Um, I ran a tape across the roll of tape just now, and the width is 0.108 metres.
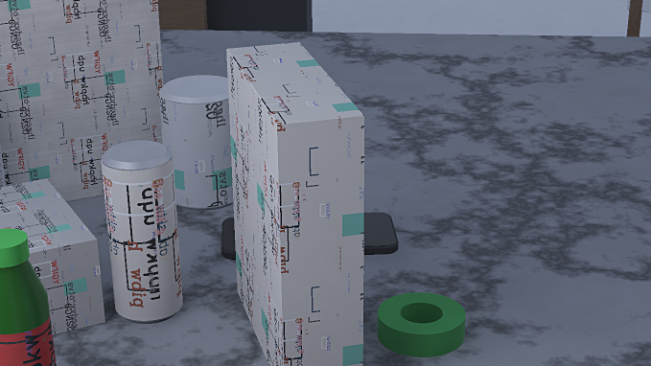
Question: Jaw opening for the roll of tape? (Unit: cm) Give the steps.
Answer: Real size ≈ 10.8 cm (as stated)
So the width is 10.8 cm.
